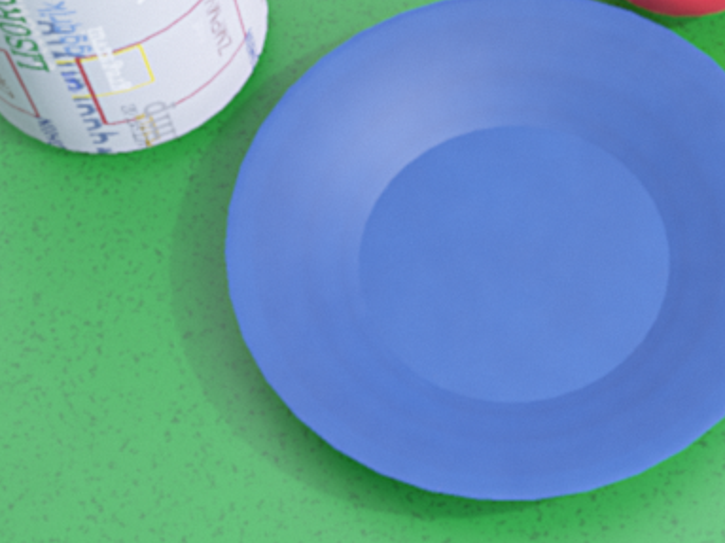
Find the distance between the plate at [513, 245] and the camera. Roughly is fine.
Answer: The plate at [513, 245] sits 0.48 meters from the camera.
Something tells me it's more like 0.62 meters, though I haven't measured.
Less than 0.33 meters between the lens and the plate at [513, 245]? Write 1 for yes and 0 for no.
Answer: 0
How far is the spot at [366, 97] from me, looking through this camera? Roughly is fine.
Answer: The spot at [366, 97] is at a depth of 0.5 meters.
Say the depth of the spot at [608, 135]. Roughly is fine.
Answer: The camera sees the spot at [608, 135] at a depth of 0.49 meters.
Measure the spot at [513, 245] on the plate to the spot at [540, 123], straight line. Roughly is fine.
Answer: A string stretched from the spot at [513, 245] on the plate to the spot at [540, 123] would measure 0.04 meters.
